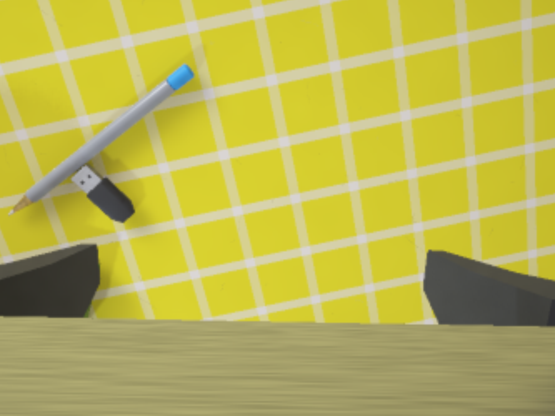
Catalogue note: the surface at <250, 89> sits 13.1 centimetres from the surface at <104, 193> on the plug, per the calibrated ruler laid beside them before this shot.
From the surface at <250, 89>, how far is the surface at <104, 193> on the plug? 13.1 centimetres
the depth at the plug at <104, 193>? About 32 centimetres
